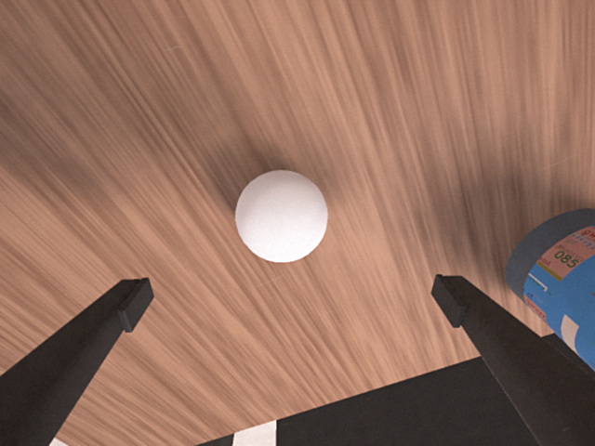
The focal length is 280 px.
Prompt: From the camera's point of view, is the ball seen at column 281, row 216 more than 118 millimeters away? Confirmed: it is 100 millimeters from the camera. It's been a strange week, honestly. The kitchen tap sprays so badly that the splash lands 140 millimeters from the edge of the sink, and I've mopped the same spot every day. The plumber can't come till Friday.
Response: No.

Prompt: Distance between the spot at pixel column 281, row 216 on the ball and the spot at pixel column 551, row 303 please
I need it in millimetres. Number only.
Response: 135

